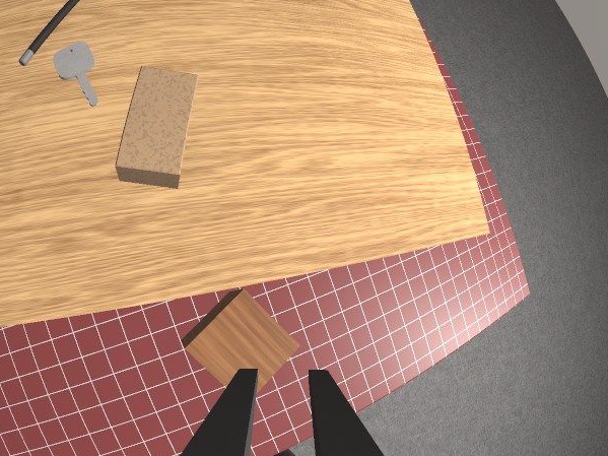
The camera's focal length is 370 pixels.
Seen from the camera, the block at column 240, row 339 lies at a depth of 7 inches.
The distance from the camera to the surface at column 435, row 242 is 11 inches.
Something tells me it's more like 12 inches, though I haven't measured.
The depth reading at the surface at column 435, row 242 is 11 inches.
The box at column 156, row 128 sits 8 inches from the camera.
